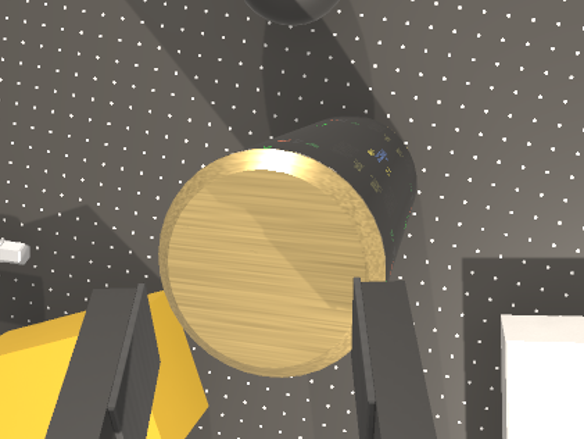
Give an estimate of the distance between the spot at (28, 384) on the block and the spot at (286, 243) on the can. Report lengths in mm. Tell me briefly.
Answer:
176 mm
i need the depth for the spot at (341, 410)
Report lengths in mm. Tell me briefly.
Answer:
Roughly 304 mm.
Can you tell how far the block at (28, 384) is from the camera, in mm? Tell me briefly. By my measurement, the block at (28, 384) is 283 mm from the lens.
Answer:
283 mm, going by the figure you gave.
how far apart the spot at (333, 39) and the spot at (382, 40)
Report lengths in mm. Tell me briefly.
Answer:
19 mm
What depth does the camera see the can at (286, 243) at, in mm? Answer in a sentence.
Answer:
It's 153 mm away.
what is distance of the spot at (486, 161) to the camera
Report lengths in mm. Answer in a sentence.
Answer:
The depth is 270 mm.
